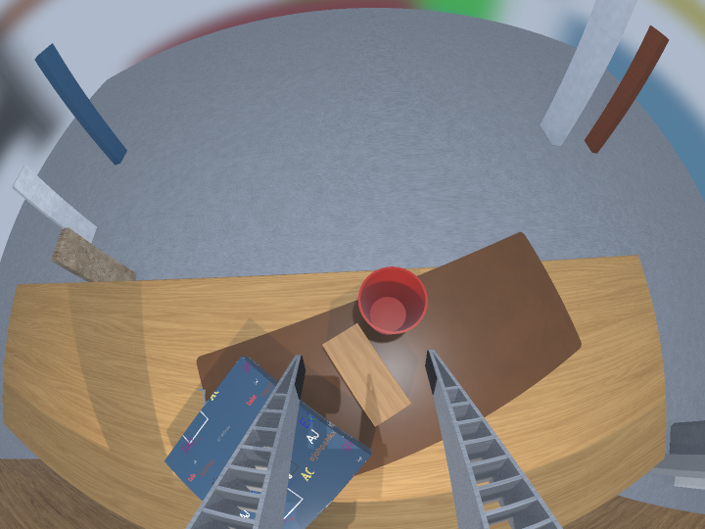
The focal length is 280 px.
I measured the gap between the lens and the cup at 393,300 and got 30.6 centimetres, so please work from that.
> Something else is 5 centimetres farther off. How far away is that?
Going by the figure you gave, it's 35.6 centimetres.
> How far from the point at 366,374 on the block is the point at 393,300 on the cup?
Straight line: 9 centimetres.
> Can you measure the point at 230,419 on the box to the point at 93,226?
It comes to 145.8 centimetres.
